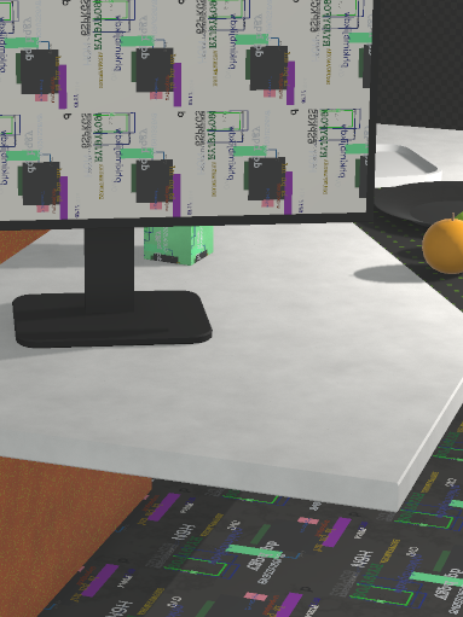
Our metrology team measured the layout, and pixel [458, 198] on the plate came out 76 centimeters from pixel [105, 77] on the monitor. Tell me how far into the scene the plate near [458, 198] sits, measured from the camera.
About 286 centimeters
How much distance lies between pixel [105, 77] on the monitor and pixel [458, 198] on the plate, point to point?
76 centimeters
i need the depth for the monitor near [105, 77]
About 226 centimeters
